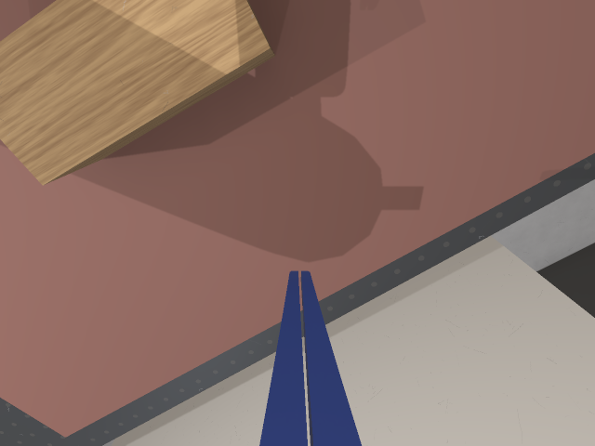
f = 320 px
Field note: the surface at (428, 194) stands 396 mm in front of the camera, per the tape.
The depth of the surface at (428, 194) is 396 mm.
